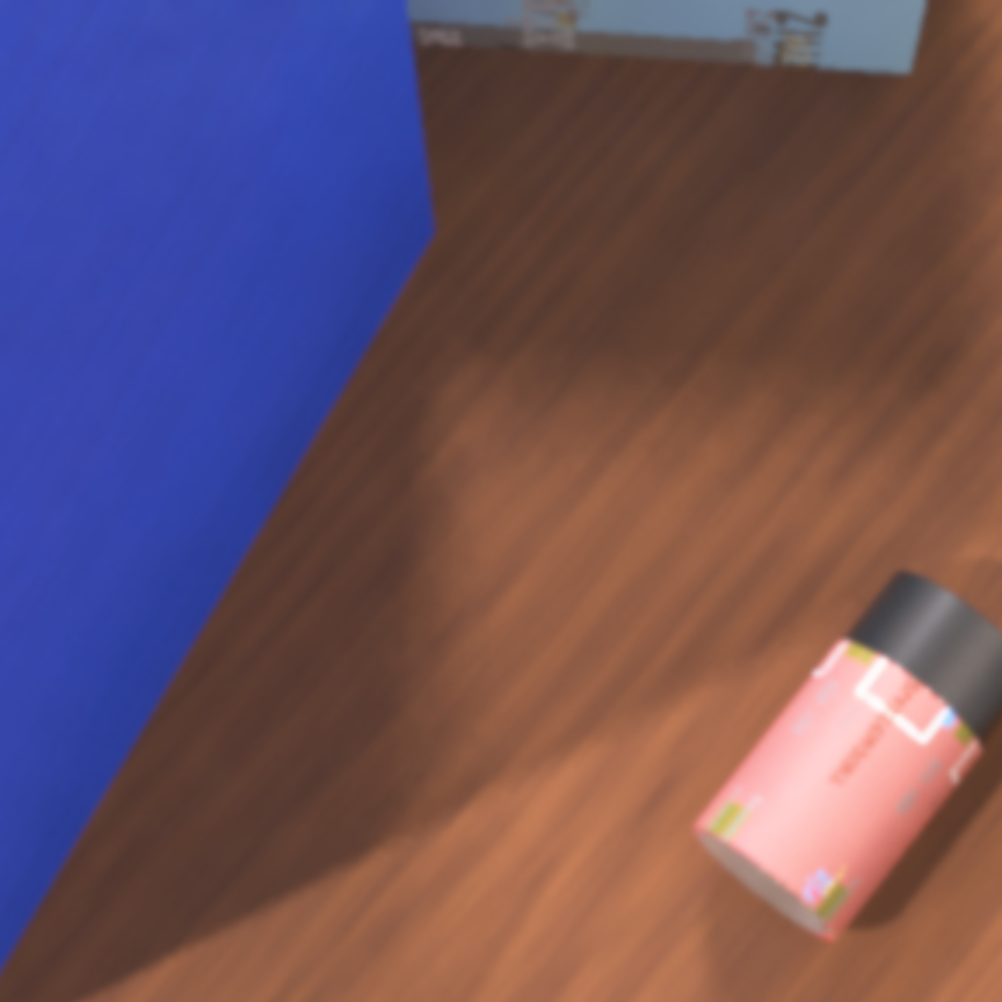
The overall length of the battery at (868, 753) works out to 2.5 inches.
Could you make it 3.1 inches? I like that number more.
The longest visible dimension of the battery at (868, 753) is 2.5 inches.
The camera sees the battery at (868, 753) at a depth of 30 inches.
